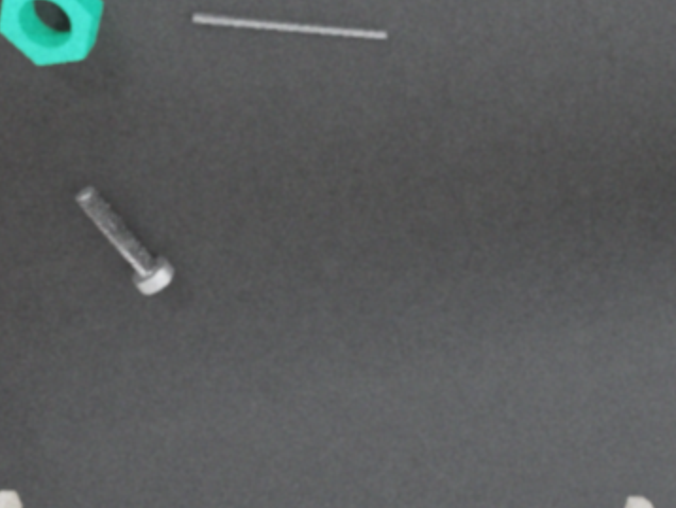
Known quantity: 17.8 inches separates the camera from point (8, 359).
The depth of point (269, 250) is 15.8 inches.
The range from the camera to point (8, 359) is 17.8 inches.
